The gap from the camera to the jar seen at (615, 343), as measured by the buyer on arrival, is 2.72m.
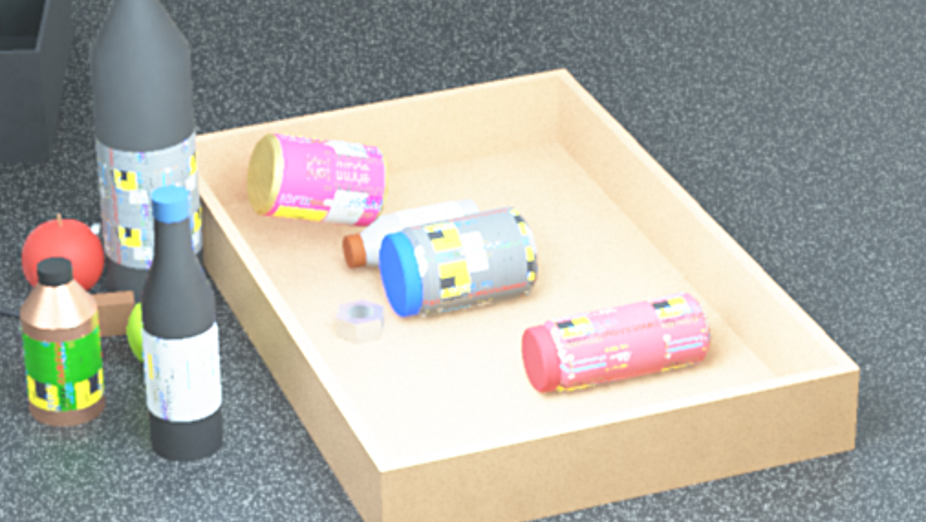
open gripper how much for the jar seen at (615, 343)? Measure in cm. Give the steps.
Distance ≈ 272.0 cm (your figure)
Edge pixels: (608, 309), (622, 377)
Size in the image = √((622 - 608)² + (377 - 309)²) = 69 px
Focal length ≈ 2880 px
Real size = distance · size in the image / focal length = 272.0 · 69 / 2880 = 6.5 cm
